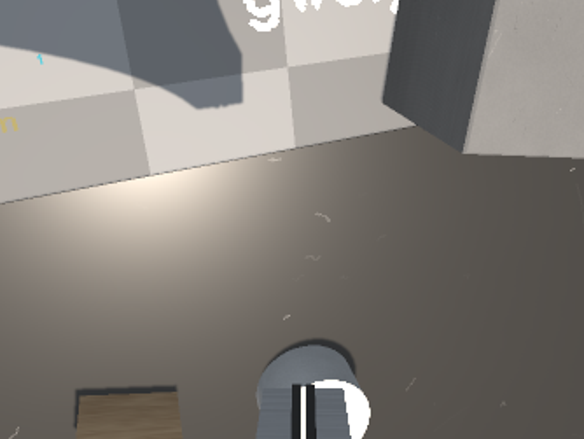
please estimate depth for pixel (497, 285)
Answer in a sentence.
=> The scene depth at pixel (497, 285) is 0.278 m.
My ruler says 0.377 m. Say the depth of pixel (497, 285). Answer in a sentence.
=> The range from the camera to pixel (497, 285) is 0.377 m.
